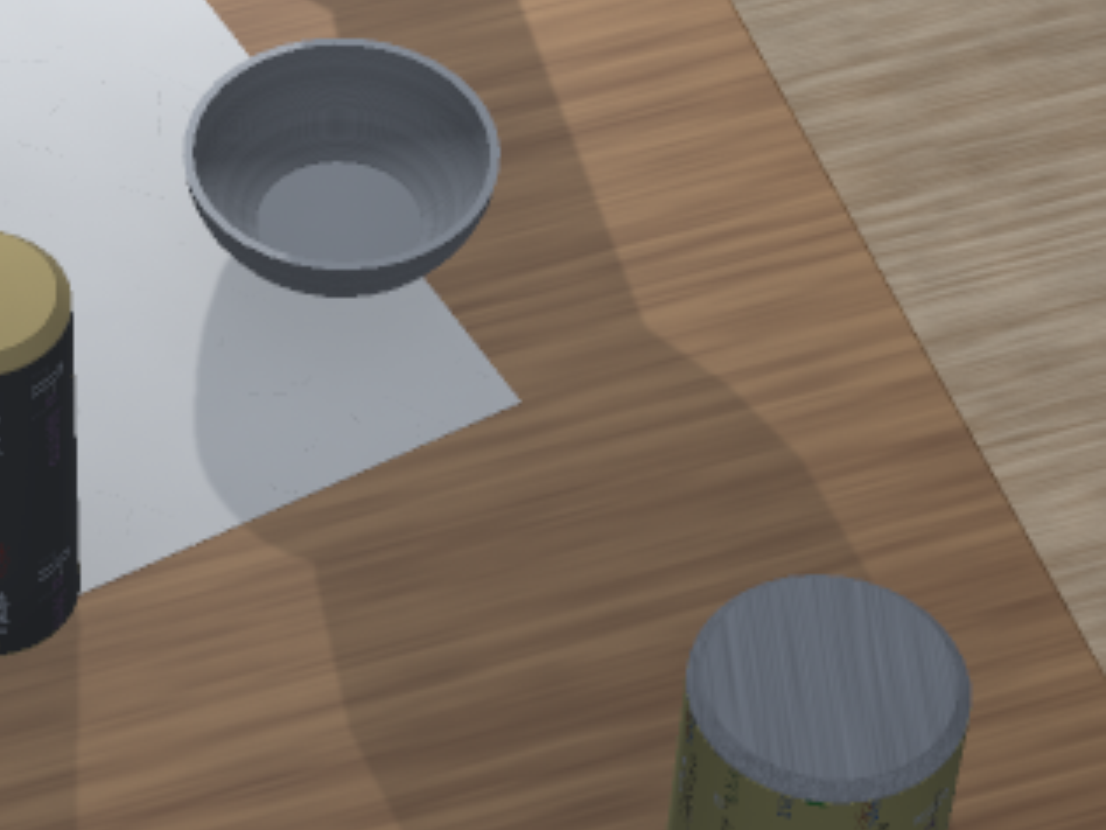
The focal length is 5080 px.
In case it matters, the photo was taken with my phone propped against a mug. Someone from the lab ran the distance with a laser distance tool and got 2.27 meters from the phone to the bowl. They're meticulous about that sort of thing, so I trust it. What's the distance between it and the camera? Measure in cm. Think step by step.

Depth = 227.0 cm (your figure)
So the depth is 227.0 cm.
